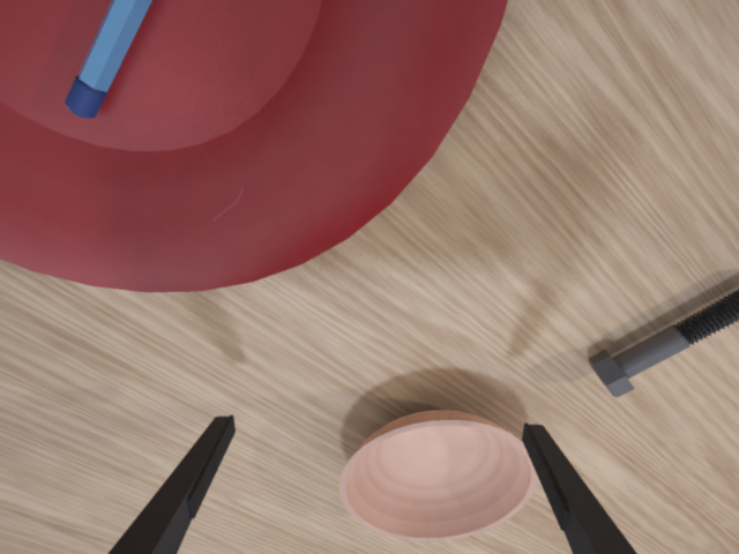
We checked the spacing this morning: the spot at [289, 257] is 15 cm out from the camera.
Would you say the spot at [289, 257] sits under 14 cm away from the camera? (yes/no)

No.

